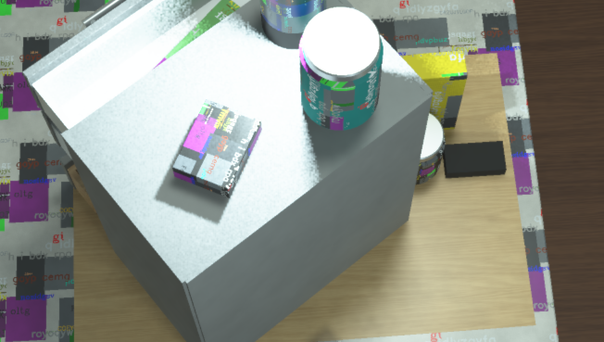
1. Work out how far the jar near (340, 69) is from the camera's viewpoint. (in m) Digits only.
1.35
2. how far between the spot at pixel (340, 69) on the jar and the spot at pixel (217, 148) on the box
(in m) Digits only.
0.18
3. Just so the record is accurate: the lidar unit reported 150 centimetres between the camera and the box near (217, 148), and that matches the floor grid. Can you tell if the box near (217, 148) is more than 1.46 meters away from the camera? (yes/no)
yes
